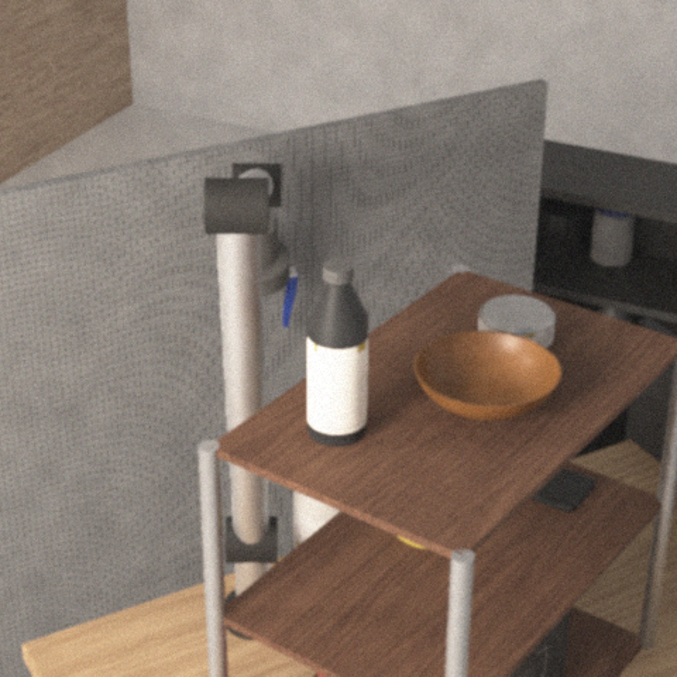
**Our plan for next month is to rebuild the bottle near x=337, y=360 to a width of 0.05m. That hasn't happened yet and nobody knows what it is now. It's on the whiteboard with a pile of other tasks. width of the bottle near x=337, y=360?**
0.06m

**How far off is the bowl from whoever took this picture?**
1.67m

